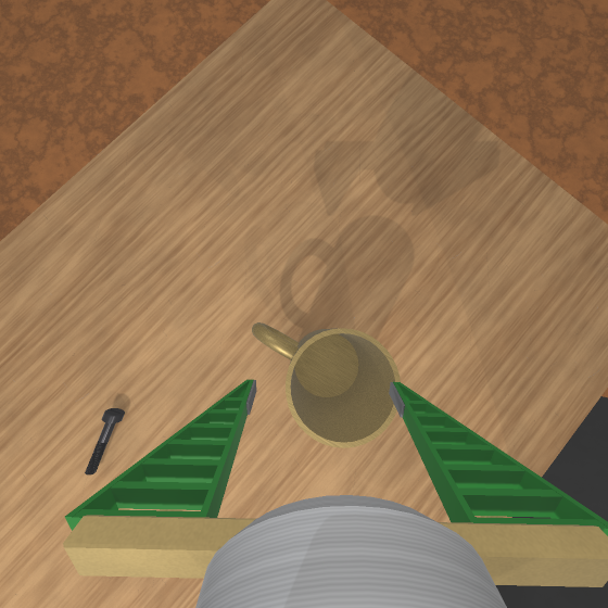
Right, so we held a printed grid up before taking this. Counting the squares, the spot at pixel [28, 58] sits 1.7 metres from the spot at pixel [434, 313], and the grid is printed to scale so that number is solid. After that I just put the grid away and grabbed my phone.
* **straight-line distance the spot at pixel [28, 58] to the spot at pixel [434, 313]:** 1.7 metres.
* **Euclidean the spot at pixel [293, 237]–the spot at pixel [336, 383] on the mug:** 0.12 metres.
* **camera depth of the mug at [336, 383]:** 0.177 metres.
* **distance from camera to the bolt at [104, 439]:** 0.166 metres.
